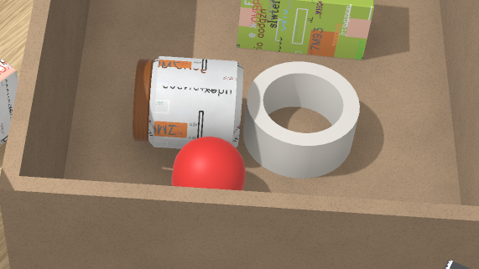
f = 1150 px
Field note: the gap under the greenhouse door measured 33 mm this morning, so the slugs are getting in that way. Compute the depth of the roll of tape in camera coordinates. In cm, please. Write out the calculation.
True size ≈ 10.3 cm
Opposite edges: (245, 113), (354, 126)
Apparent size = √((354 - 245)² + (126 - 113)²) = 110 px
Depth = focal length × true size / apparent size = 1150 × 10.3 / 110 = 107.7 cm
